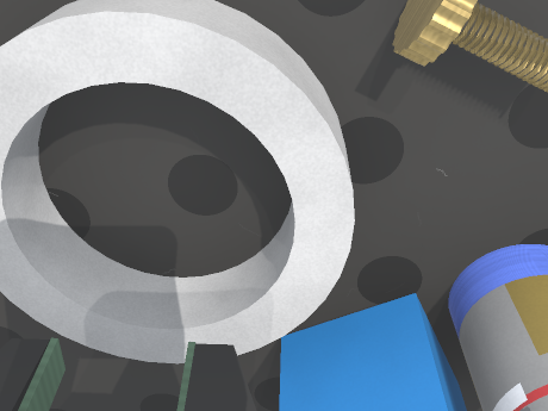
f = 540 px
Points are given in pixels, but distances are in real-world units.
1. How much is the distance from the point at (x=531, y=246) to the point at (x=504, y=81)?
5.5 centimetres.
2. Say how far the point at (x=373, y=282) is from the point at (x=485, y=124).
6.1 centimetres.
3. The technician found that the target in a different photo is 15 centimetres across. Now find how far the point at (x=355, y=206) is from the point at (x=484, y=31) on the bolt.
6.2 centimetres.
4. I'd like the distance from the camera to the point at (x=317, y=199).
13.5 centimetres.
